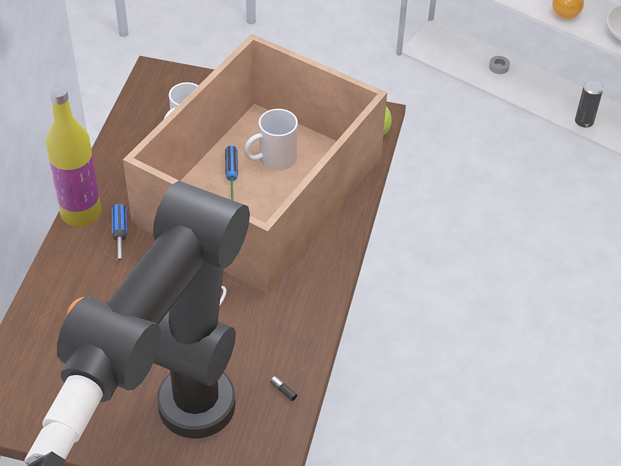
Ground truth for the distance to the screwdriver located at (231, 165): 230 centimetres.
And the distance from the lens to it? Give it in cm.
230 centimetres
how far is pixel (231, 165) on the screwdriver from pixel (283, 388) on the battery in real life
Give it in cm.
about 51 centimetres
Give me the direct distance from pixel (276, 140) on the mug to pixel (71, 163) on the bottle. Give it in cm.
about 39 centimetres
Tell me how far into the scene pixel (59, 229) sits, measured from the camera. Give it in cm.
about 222 centimetres
